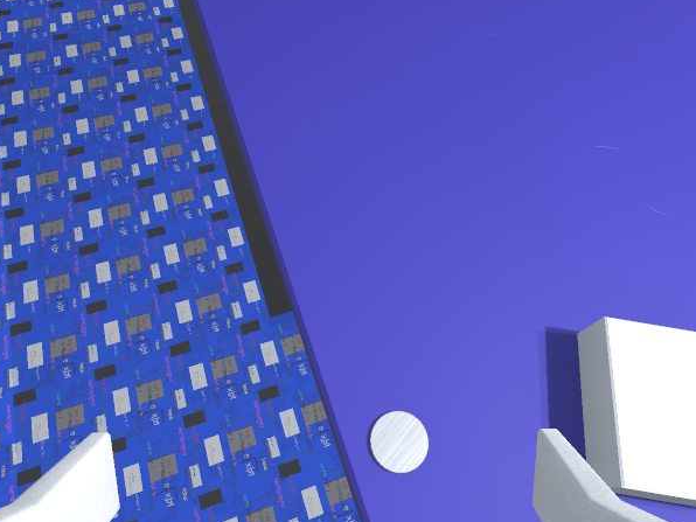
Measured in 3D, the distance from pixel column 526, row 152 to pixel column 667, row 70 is 132 millimetres.
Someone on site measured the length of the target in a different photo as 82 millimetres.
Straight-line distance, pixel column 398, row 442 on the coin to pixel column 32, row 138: 1574 millimetres.
